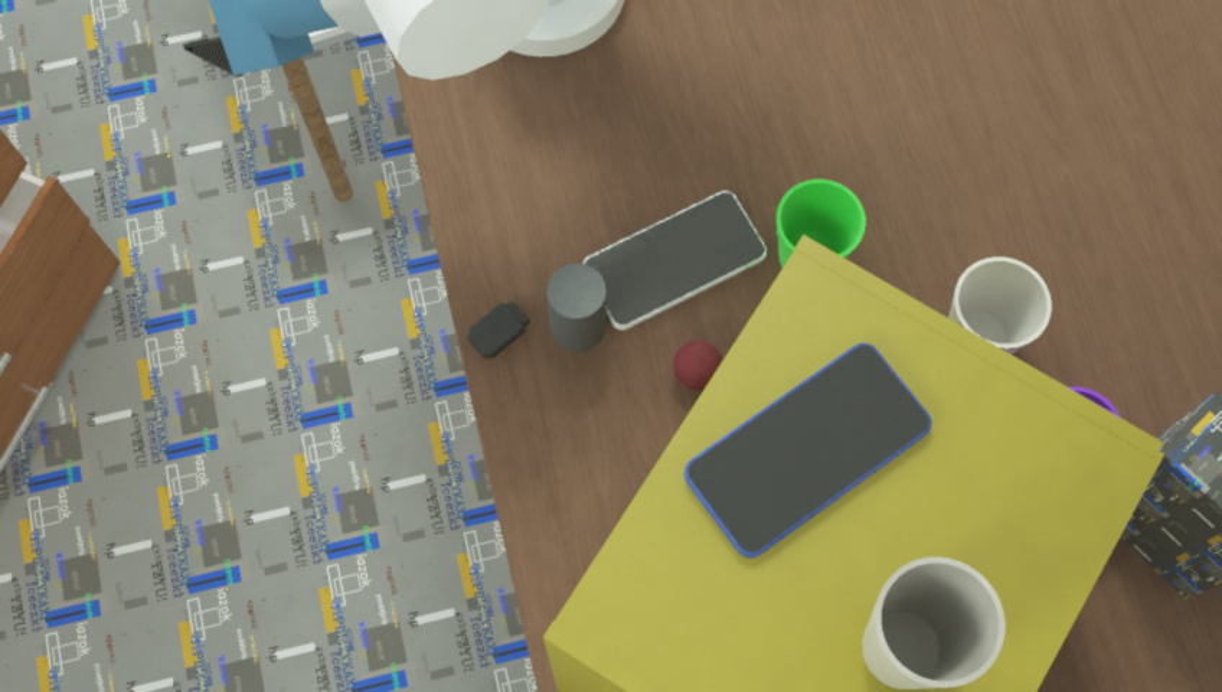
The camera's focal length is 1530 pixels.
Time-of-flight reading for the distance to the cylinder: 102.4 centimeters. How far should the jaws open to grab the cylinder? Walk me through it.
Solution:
Distance = 102.4 cm (your figure)
Endpoints: (549, 307), (605, 307)
Size in the image = 605 − 549 = 56 px
Physical size = distance × size in the image / focal length = 102.4 × 56 / 1530 = 3.7 cm
